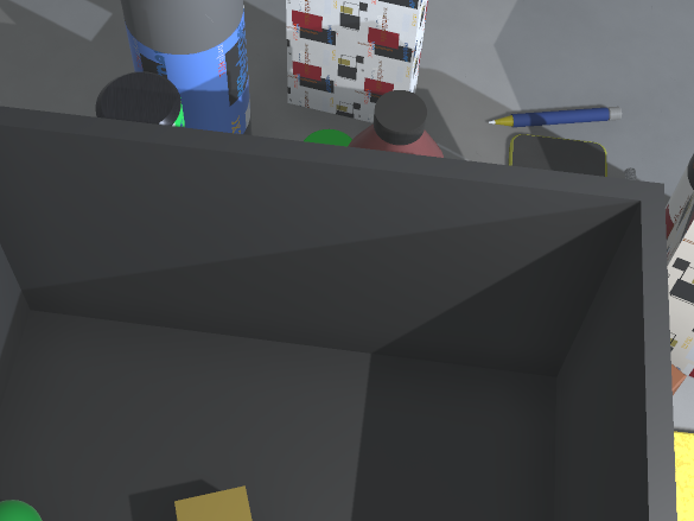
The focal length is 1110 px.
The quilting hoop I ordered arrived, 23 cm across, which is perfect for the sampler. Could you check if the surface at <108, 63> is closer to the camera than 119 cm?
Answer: Yep.
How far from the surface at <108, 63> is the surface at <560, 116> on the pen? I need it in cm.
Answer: Around 35 cm.
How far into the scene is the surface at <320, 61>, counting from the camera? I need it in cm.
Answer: Around 80 cm.
